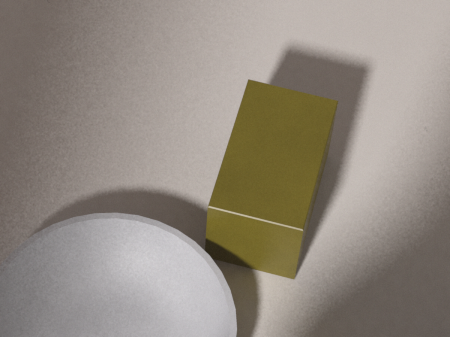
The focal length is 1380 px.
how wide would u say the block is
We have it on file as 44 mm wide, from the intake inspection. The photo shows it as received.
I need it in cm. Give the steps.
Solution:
True span = 4.4 cm (as stated)
There's nothing to calculate: the width is 4.4 cm.
